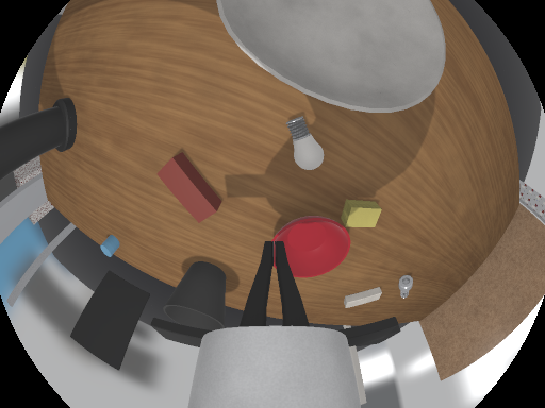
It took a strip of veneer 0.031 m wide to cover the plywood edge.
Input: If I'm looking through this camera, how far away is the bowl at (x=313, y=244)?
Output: Its depth is about 0.221 m.
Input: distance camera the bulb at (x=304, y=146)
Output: Estimated at 0.142 m.
